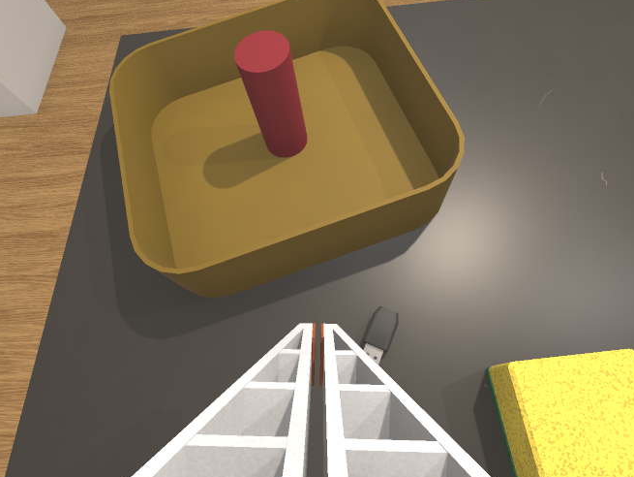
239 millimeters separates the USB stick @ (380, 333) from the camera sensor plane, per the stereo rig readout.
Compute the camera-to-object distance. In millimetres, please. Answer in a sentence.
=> That's given as 239 millimeters.
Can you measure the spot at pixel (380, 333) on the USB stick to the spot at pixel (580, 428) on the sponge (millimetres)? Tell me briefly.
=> Straight line: 109 millimeters.
